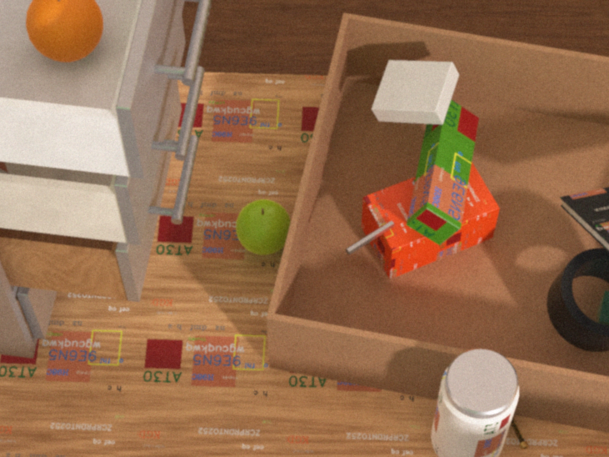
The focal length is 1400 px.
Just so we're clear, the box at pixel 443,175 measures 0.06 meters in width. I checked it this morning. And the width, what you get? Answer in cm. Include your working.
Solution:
Physical size = 6.0 cm (your figure)
No estimate is needed, so the answer is 6.0 cm.
